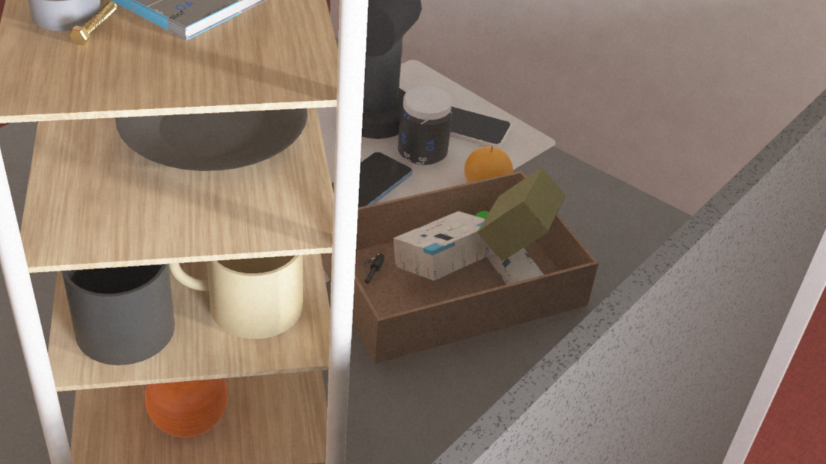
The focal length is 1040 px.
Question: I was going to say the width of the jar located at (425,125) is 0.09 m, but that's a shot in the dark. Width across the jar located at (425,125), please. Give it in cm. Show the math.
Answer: Depth ≈ 152.9 cm
Edge pixels: (399, 123), (451, 127)
Size in the image = √((451 − 399)² + (127 − 123)²) = 52 px
Physical size = depth × size in the image / focal length = 152.9 × 52 / 1040 = 7.6 cm
